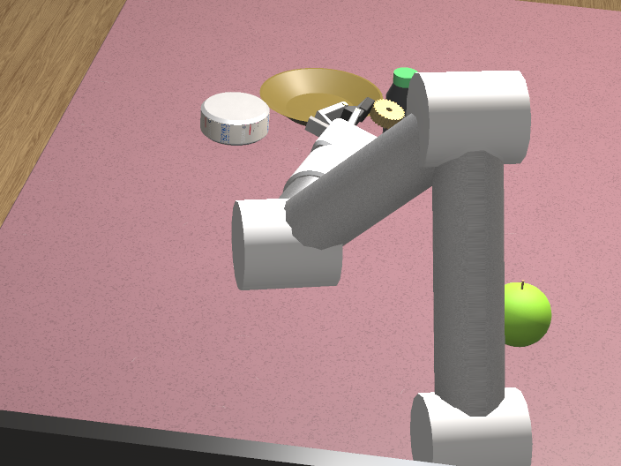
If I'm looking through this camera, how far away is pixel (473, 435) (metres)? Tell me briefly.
1.46 m or so.
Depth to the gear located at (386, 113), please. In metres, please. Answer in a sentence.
The camera is 1.74 m from the gear located at (386, 113).
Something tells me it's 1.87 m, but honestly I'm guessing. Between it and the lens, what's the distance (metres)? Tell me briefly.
Roughly 1.74 m.
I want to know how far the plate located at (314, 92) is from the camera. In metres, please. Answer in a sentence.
Its depth is about 2.27 m.
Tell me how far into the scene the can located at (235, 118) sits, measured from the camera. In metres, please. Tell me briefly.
Close to 2.12 m.
